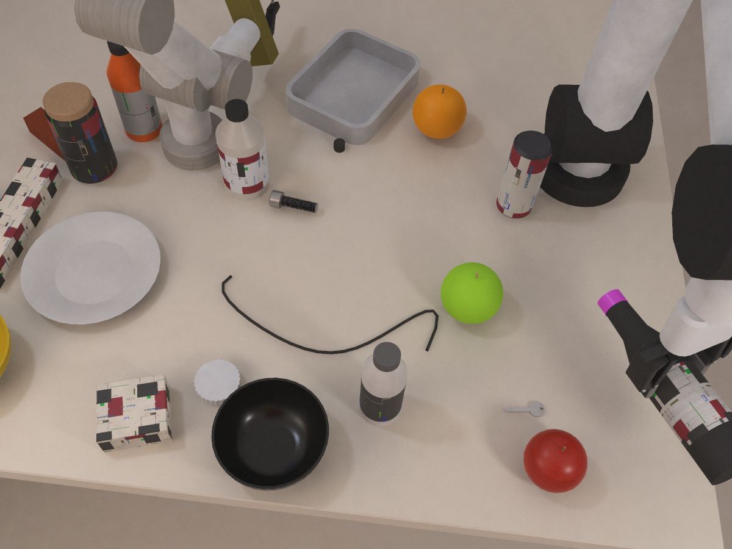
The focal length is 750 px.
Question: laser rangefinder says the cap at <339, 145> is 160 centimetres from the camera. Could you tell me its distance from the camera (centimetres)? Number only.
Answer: 160

